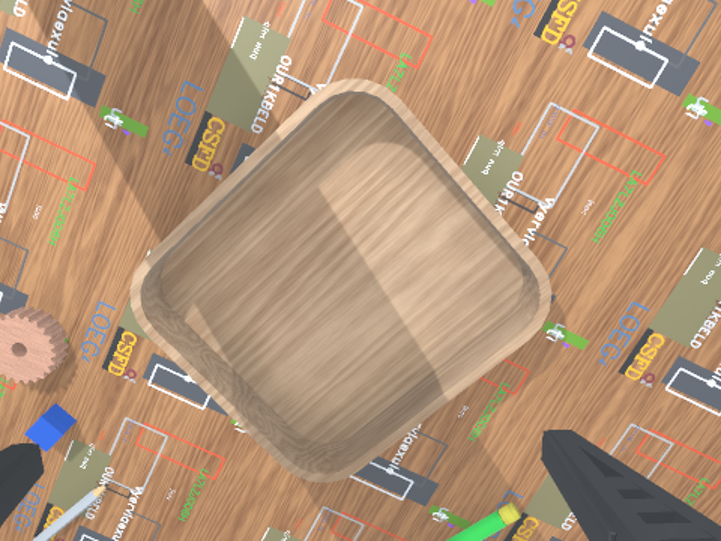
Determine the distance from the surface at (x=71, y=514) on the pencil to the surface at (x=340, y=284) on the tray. Estimated: 28.1 cm.
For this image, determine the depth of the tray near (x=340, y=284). It's 39.3 cm away.
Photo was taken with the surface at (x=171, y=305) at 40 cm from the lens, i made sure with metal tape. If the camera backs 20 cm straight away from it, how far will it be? Going by the figure you gave, it's 60 cm.
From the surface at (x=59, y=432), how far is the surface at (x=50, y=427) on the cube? I get 0.7 cm.
